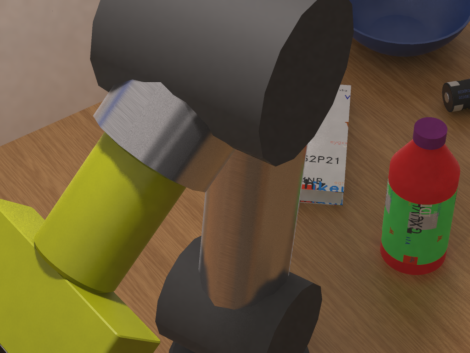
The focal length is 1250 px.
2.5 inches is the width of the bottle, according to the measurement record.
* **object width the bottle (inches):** 2.5
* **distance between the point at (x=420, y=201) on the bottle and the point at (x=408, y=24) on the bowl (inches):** 16
